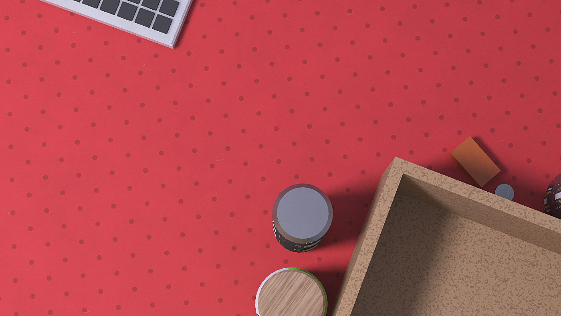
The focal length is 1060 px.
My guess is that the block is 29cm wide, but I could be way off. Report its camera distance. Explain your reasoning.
Real size ≈ 2.9 cm
Edge pixels: (463, 172), (485, 153)
Apparent size = √((485 − 463)² + (172 − 153)²) = 29 px
Depth = focal length × real size ÷ apparent size = 1060 × 2.9 ÷ 29 = 106.0 cm
